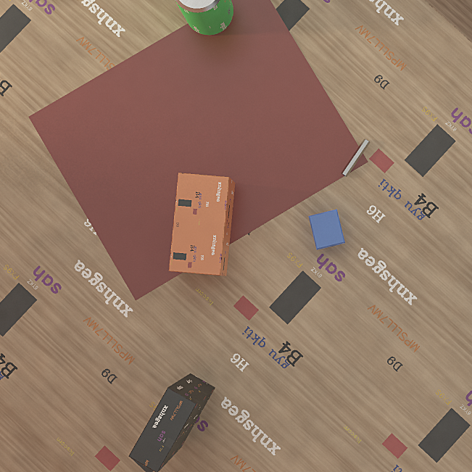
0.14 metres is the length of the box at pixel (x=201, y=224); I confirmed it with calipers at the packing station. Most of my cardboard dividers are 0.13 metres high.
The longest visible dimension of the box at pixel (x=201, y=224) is 0.14 metres.
